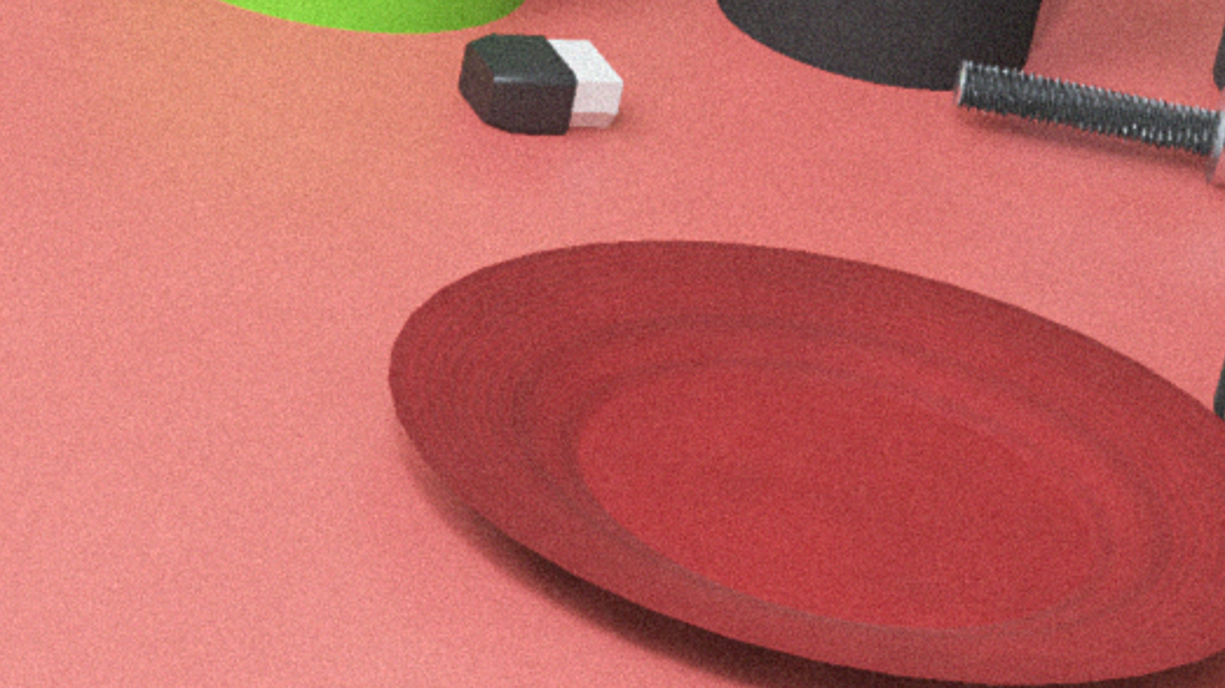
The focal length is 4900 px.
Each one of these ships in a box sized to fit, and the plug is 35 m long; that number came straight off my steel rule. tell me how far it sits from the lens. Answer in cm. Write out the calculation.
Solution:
35 m can't be right, so I'll go by the picture.
Actual span ≈ 3.5 cm
Opposite edges: (460, 84), (621, 84)
Span in pixels = 621 - 460 = 161 px
Depth = focal length × actual span / span in pixels = 4900 × 3.5 / 161 = 106.5 cm
